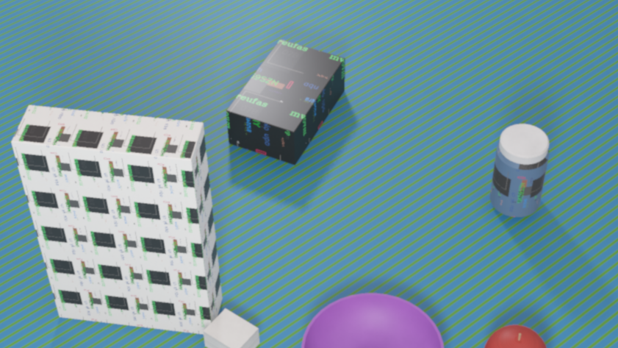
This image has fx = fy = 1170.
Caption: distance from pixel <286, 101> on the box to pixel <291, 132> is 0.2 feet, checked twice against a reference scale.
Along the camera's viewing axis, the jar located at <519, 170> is 5 feet out.
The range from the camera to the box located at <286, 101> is 5.5 feet.
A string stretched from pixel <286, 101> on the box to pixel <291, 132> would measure 0.2 feet.
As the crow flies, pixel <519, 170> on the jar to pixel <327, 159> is 1 foot.
